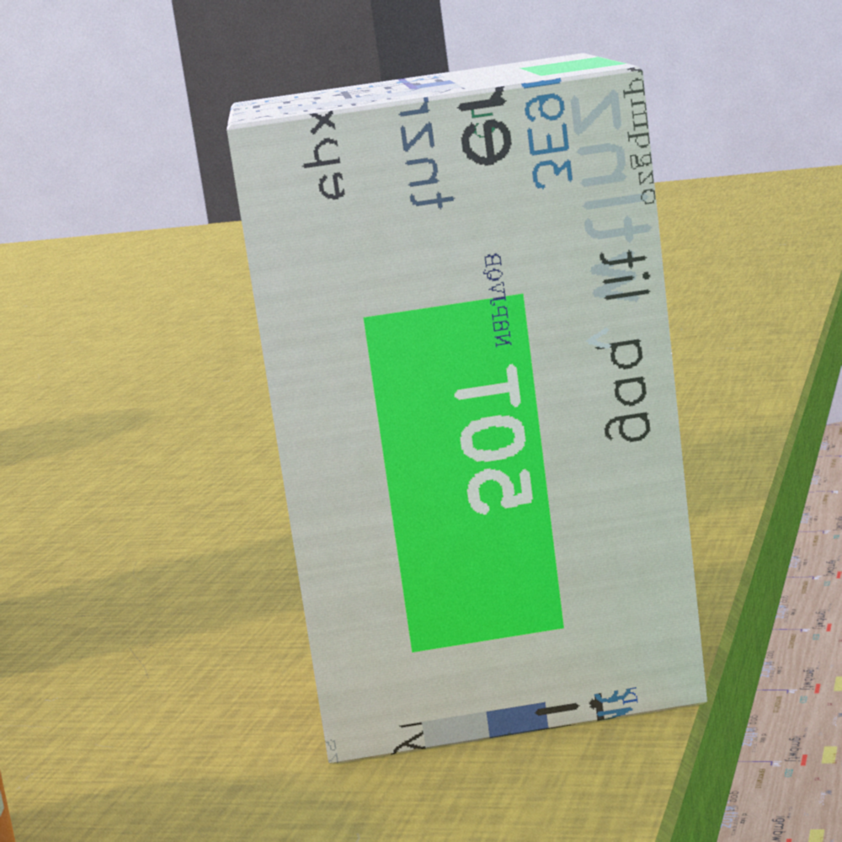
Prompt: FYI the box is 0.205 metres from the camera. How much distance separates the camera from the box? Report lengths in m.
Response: 0.205 metres

